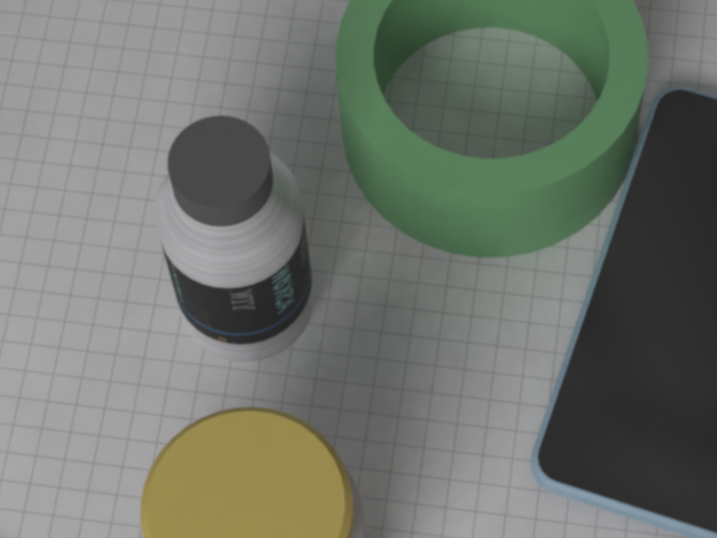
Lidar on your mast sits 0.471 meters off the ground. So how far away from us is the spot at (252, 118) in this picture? 0.776 meters.
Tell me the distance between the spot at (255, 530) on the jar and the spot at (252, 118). 0.212 meters.
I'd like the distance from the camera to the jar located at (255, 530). 0.602 meters.
